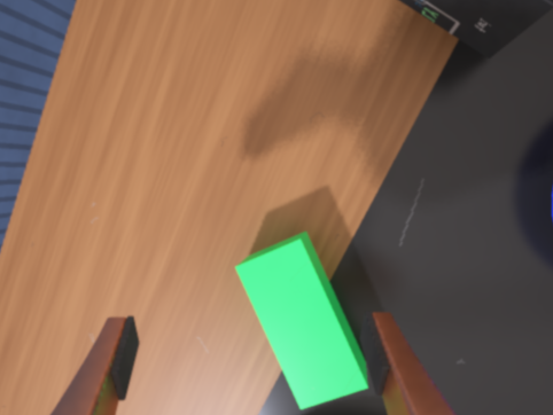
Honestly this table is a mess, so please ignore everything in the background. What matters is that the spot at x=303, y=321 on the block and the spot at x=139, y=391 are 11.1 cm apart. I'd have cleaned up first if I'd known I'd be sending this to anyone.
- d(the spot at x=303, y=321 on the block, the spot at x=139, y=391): 11.1 cm
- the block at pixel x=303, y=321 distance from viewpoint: 18.9 cm
